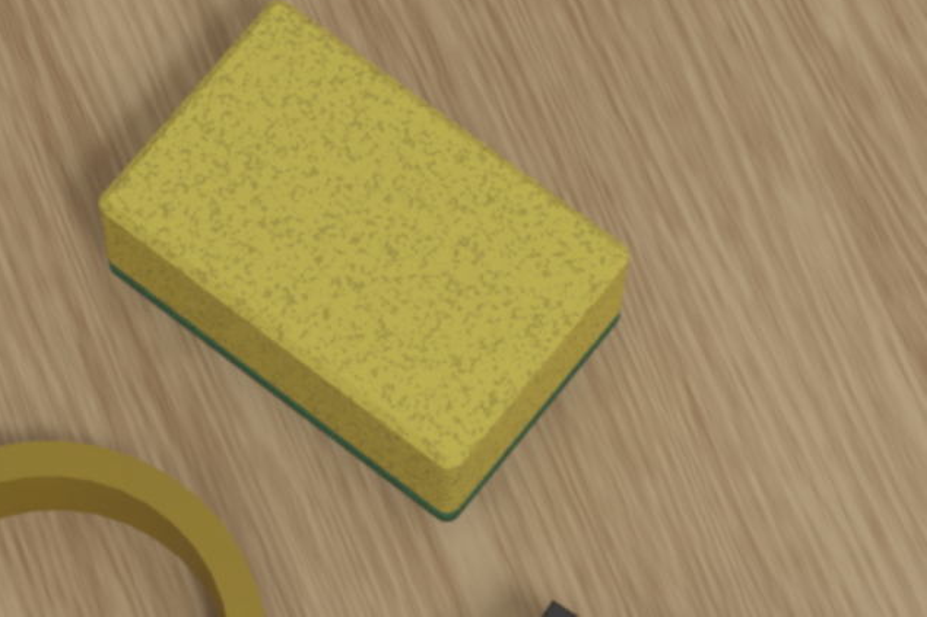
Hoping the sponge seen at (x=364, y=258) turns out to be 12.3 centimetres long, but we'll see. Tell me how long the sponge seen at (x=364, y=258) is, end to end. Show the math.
Distance from the camera ≈ 92.1 cm
Edge pixels: (174, 112), (554, 400)
Size in pixels = sqrt((554 - 174)^2 + (400 - 112)^2) = 477 px
Focal length ≈ 4370 px
True size = distance from the camera * size in pixels / focal length = 92.1 * 477 / 4370 = 10.1 cm
